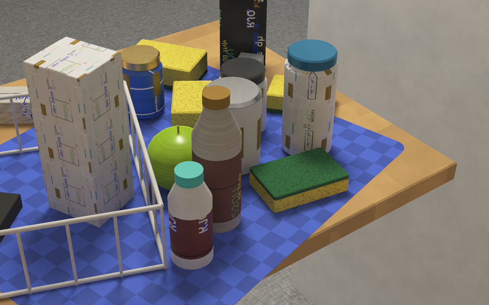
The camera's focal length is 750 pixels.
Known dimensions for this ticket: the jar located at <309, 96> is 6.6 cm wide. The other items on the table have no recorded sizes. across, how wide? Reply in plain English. The stated value is 6.6 cm.
